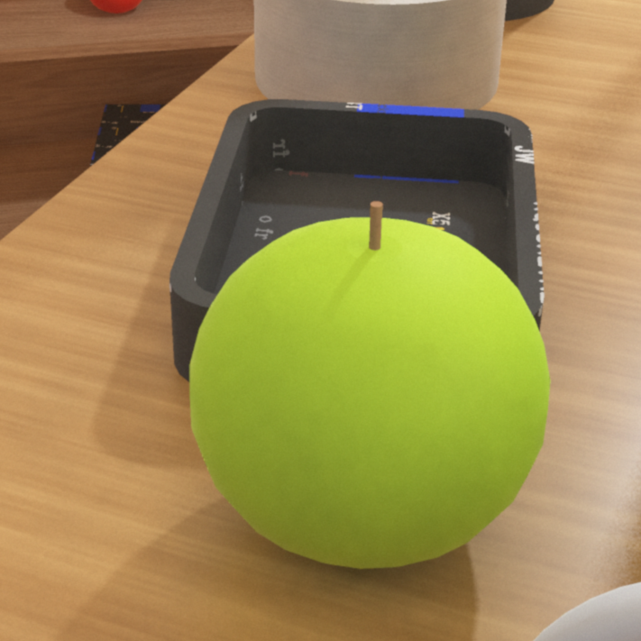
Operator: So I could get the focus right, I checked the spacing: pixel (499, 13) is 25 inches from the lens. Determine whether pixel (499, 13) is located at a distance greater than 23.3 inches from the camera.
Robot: yep
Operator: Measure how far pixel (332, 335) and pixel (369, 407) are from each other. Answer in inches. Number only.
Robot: 0.8
